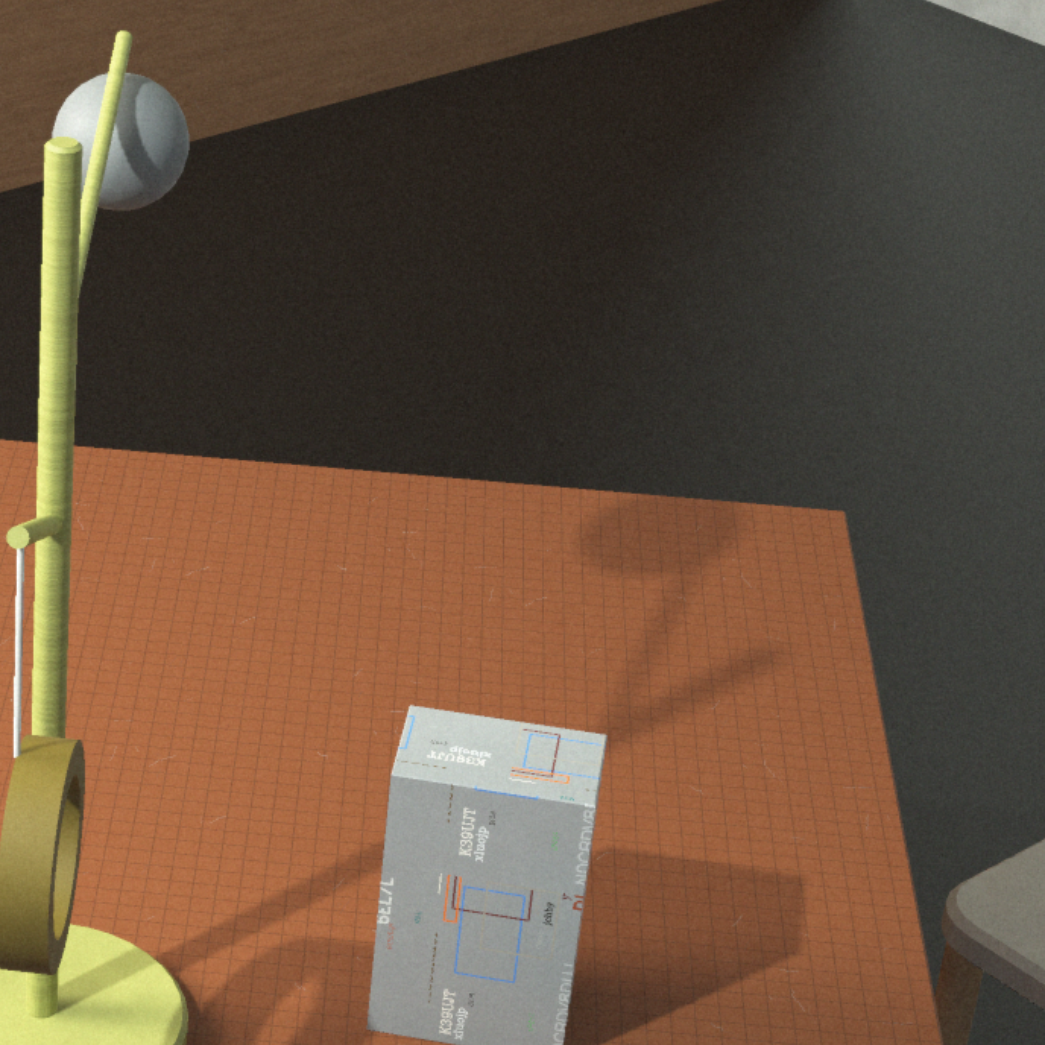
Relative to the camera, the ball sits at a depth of 1.46 m.
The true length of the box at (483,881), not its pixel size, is 0.17 m.
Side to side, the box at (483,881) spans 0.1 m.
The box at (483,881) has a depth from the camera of 1.52 m.
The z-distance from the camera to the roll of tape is 1.35 m.
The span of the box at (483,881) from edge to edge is 0.1 m.
